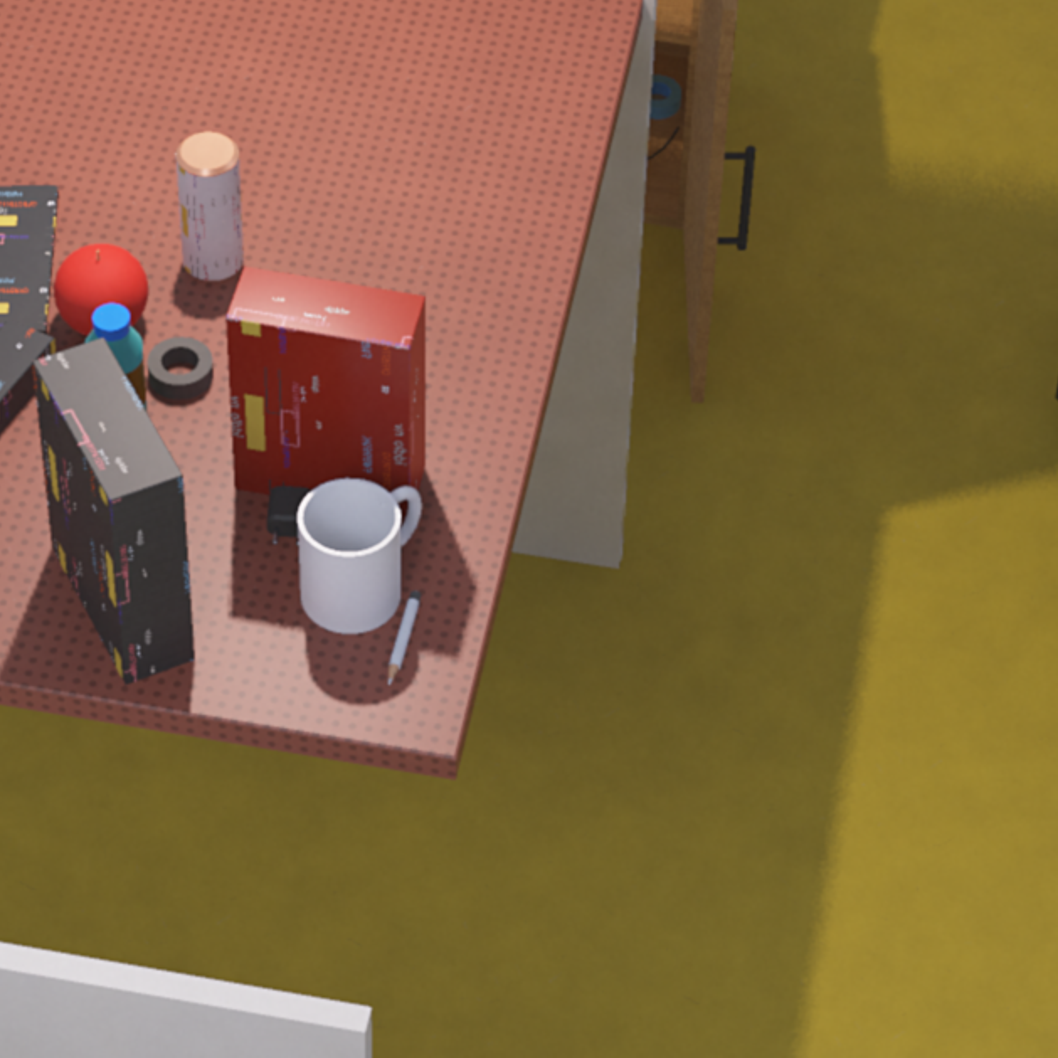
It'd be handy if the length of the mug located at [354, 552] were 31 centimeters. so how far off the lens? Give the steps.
Real size ≈ 12.0 cm
Opposite edges: (342, 631), (364, 481)
Apparent size = √((364 − 342)² + (631 − 481)²) = 152 px
Focal length ≈ 3860 px
Depth = focal length × real size ÷ apparent size = 3860 × 12.0 ÷ 152 = 304.7 cm
